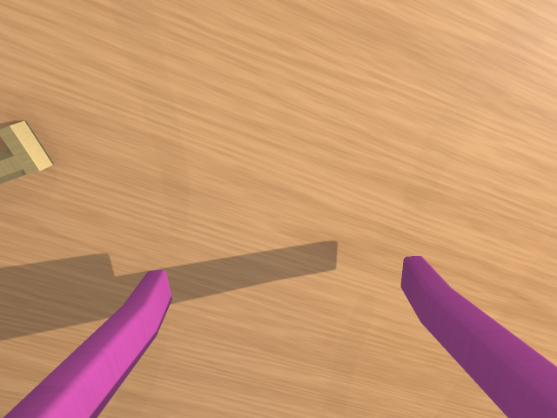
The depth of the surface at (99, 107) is 11.7 centimetres.
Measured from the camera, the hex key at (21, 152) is 11.4 centimetres away.
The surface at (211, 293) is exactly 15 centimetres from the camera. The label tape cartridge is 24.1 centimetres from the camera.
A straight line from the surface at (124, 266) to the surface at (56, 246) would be 2.7 centimetres long.
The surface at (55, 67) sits 11.1 centimetres from the camera.
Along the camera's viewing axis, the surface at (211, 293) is 15 centimetres out.
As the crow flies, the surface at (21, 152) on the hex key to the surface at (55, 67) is 3 centimetres.
